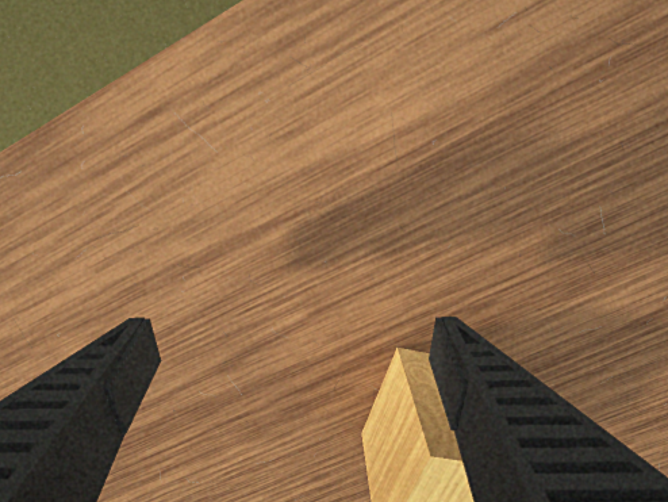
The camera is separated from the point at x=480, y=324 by 16.3 cm.
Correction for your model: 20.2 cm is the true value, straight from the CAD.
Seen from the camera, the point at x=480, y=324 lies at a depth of 20.2 cm.
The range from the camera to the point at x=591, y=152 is 16.8 cm.
